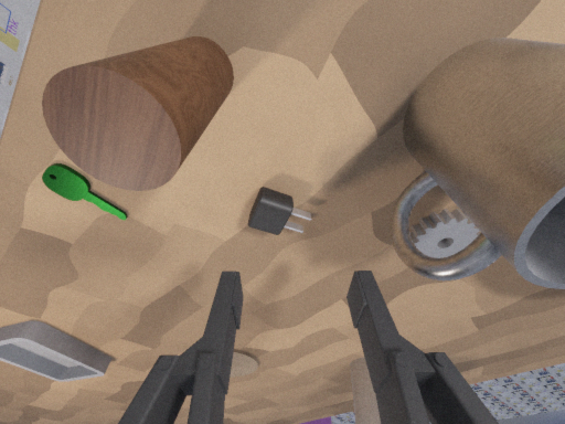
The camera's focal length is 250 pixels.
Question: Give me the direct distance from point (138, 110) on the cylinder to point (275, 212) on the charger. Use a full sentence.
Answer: A string stretched from point (138, 110) on the cylinder to point (275, 212) on the charger would measure 10.7 cm.

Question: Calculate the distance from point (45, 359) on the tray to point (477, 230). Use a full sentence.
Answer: Measured in 3D, the distance from point (45, 359) on the tray to point (477, 230) is 52.5 cm.

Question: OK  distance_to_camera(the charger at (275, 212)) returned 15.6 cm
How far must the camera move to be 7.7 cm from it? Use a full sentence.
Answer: That comes to 7.9 cm.

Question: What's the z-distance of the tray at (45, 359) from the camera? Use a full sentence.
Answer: Along the camera's viewing axis, the tray at (45, 359) is 33.7 cm out.

